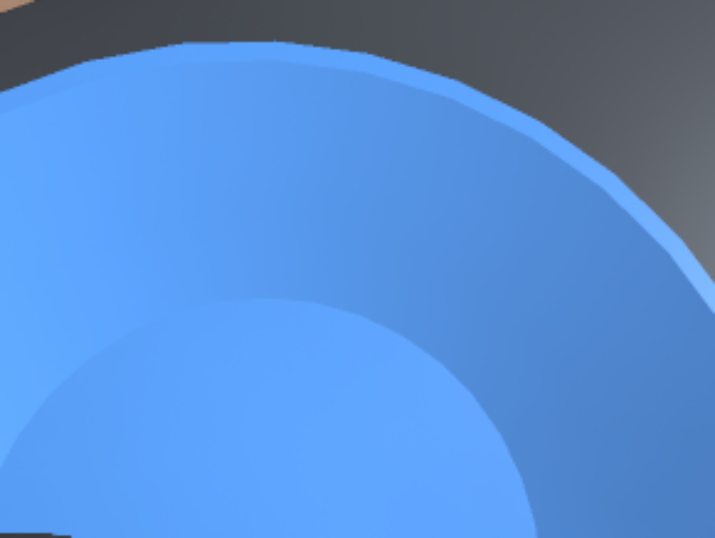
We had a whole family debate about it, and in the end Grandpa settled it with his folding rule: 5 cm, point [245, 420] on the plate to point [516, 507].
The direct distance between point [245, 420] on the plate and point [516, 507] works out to 5 cm.
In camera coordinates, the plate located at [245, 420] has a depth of 13 cm.
